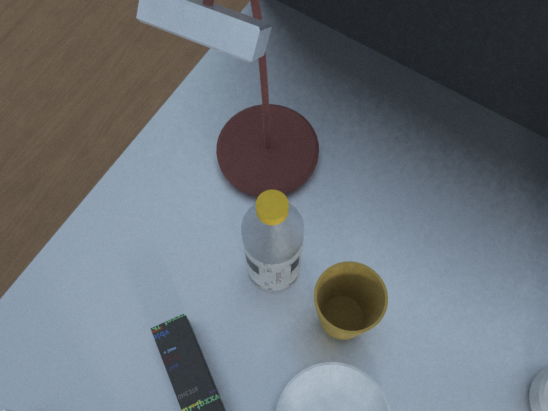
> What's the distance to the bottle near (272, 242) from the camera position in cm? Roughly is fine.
59 cm.
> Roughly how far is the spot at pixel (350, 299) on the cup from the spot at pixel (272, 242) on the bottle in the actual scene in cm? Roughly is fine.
18 cm.
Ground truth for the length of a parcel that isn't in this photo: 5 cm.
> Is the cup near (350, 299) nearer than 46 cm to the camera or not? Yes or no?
No.
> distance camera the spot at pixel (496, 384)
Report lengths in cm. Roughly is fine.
68 cm.
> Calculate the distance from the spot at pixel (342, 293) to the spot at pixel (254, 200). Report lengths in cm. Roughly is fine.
16 cm.
